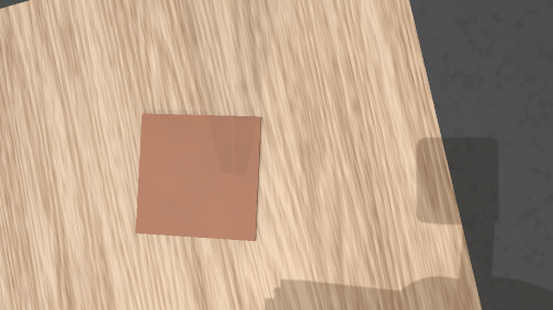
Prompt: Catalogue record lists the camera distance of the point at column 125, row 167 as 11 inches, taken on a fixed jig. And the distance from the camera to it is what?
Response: That's 11 inches.

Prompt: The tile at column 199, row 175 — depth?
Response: That's 10.7 inches.

